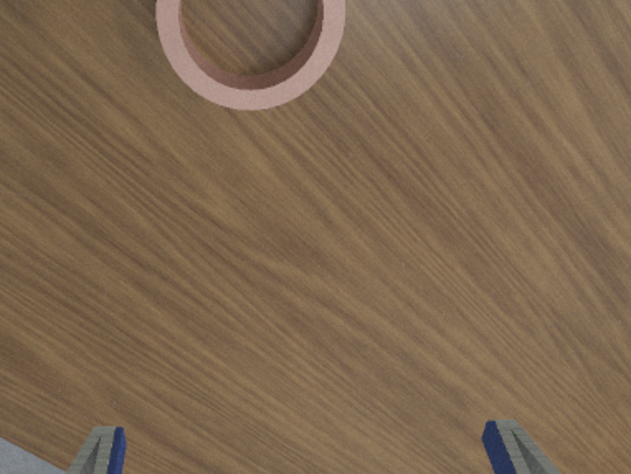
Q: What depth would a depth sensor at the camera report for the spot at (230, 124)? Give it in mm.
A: 408
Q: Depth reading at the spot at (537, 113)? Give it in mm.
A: 430
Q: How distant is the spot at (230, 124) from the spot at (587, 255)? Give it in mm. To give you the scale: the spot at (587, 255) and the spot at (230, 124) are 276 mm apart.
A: 276
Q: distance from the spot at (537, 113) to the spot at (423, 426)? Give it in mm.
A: 291
